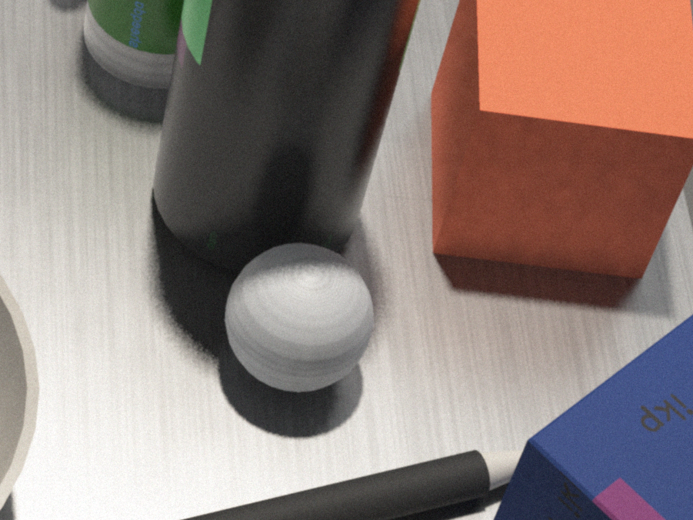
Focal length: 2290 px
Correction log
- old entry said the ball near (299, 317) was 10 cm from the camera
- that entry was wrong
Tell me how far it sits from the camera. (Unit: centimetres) 59.5 cm.
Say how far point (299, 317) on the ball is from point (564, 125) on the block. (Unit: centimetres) 9.1 cm.
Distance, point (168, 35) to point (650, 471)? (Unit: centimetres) 20.8 cm.
